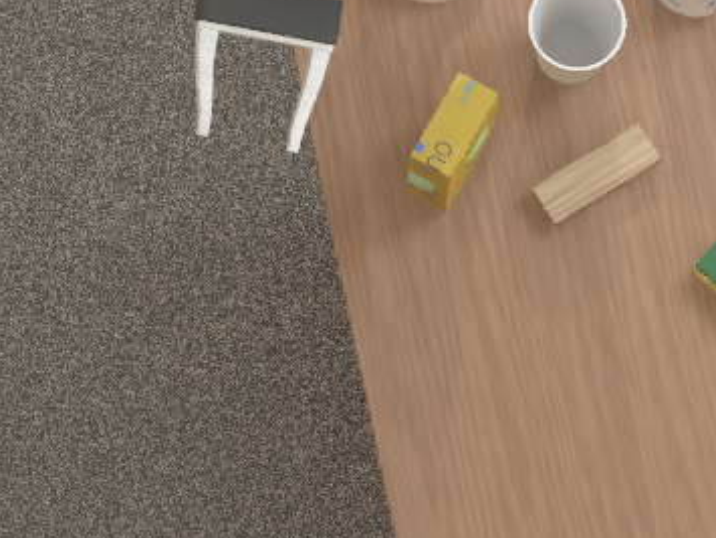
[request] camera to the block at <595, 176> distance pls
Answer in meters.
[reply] roughly 3.02 m
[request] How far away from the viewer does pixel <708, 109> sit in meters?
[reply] roughly 3.06 m
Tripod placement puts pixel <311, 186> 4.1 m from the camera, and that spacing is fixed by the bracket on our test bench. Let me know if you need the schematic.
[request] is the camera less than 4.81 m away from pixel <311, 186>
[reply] yep
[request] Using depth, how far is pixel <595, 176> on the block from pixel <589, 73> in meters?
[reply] roughly 0.1 m
